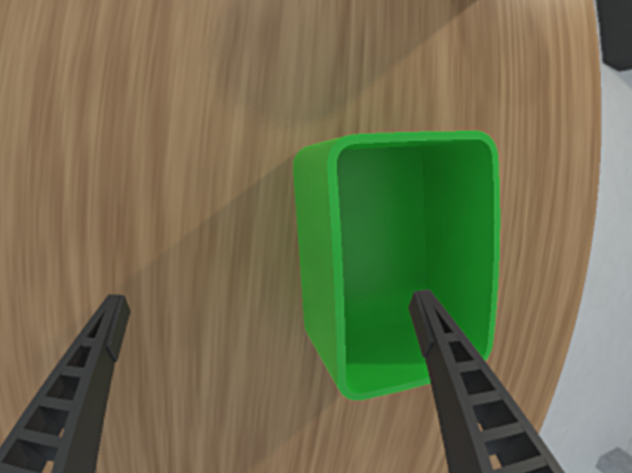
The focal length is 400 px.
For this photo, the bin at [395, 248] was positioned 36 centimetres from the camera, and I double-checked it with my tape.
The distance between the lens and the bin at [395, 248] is 36 centimetres.
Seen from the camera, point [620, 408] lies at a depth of 236.6 centimetres.
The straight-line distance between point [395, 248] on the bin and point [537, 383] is 30.7 centimetres.
